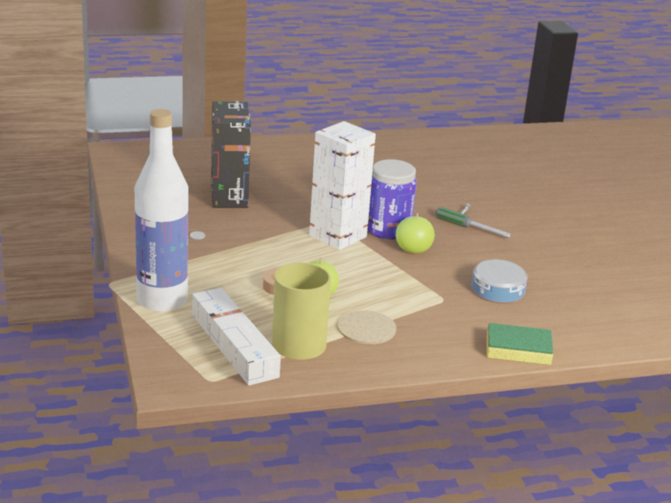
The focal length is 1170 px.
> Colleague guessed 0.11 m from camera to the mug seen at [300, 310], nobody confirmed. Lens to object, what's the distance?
Approx. 1.62 m
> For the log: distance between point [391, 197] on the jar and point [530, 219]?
Approx. 0.3 m
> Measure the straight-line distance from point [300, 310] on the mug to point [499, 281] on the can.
Approx. 0.36 m
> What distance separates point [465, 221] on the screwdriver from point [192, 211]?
Approx. 0.47 m
